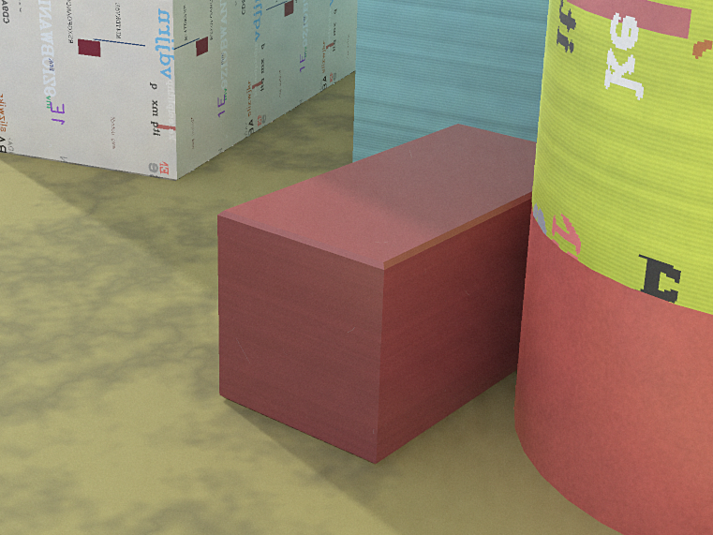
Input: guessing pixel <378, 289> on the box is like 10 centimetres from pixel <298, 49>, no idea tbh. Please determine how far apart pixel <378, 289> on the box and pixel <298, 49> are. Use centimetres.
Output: 21.5 cm
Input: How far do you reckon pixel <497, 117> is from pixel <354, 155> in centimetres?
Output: 4.3 cm
